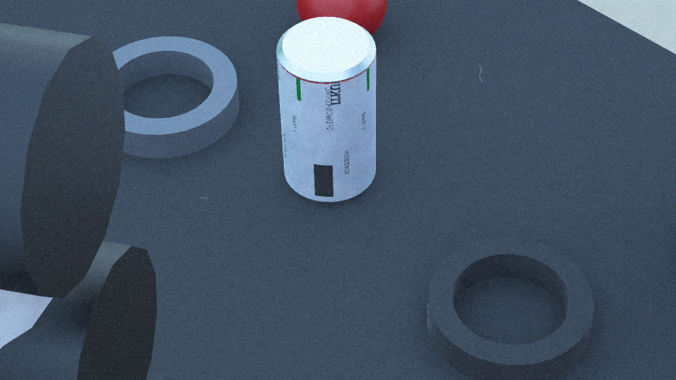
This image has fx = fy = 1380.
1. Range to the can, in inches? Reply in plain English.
35.9 inches from the camera.
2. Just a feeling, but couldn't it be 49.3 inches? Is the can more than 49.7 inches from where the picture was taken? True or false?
false
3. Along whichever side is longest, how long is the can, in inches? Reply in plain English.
5.2 inches, roughly.
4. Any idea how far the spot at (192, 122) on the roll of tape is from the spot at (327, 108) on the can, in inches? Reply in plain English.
~5.4 inches
